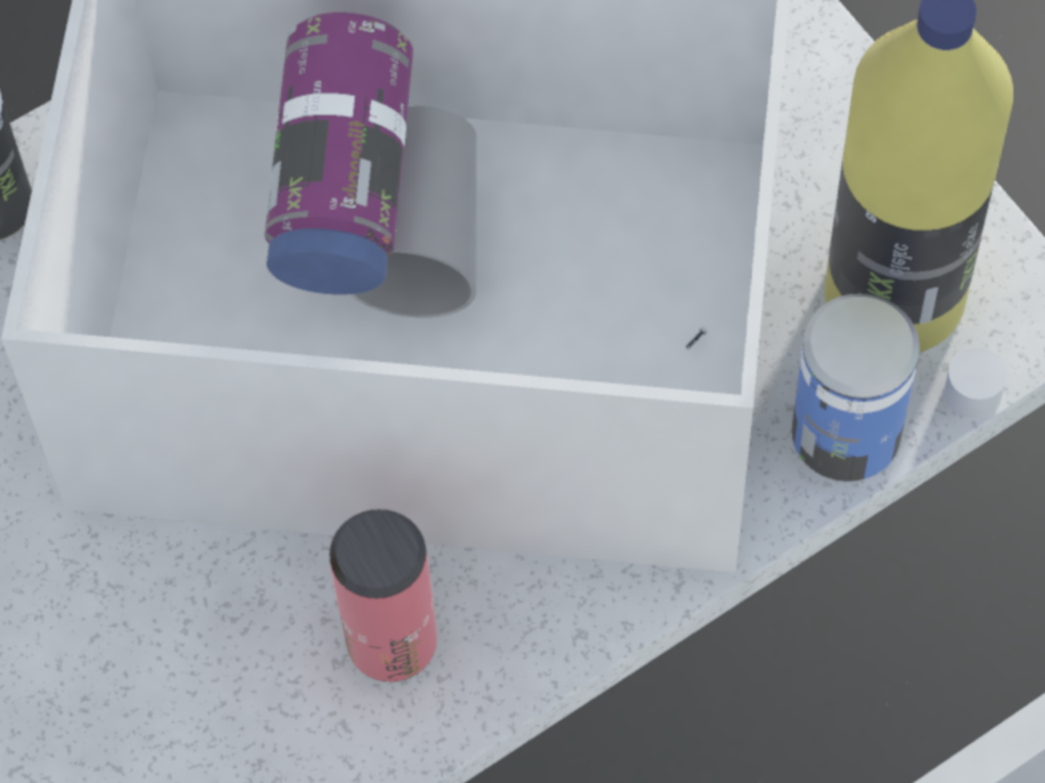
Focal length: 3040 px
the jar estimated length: 0.16 m
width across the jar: 0.07 m
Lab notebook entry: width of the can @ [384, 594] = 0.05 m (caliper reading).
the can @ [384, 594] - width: 0.05 m
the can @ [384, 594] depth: 1.62 m
